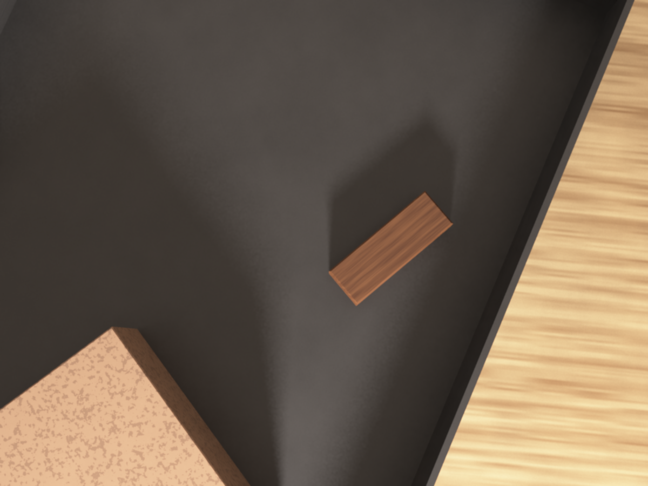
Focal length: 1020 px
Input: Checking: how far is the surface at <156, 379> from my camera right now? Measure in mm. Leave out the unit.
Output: 645
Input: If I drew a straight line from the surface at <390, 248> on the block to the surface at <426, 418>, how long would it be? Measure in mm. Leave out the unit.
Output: 120
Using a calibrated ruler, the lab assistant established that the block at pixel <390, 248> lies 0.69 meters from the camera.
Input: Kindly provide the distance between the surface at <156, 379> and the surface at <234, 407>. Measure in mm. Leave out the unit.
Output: 77
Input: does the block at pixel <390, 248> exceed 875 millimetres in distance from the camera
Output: No
